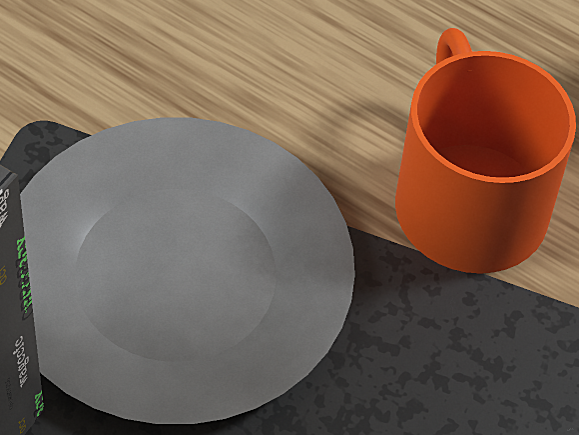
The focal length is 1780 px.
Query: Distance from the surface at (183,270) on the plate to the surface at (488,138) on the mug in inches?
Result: 7.1
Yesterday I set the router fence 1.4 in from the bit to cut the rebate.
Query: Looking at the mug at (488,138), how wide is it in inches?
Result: 3
